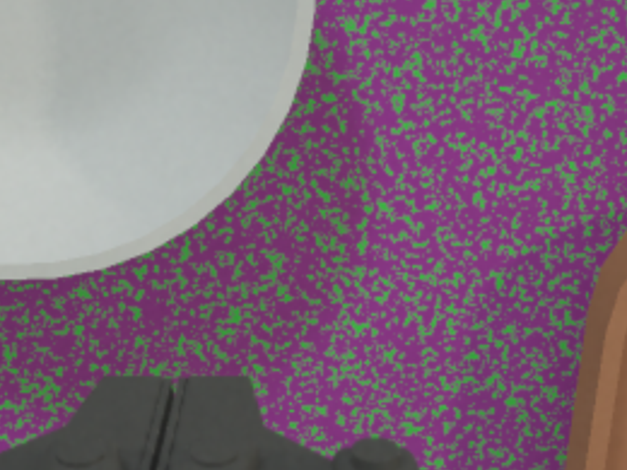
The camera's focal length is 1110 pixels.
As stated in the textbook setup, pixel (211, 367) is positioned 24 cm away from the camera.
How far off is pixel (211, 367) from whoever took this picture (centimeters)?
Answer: 24 cm.
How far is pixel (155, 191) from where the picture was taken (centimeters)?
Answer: ~20.8 cm.
